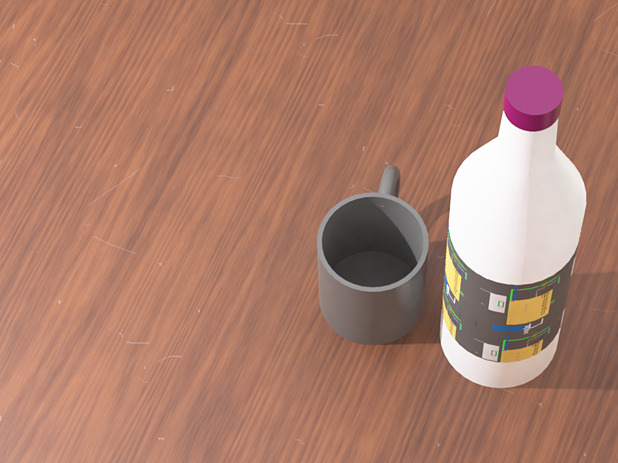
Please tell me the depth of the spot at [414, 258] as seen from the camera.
132.7 cm
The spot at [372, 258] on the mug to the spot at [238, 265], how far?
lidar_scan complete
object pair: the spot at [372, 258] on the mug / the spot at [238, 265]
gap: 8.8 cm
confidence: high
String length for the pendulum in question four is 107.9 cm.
8.8 cm
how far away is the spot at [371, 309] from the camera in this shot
127.7 cm
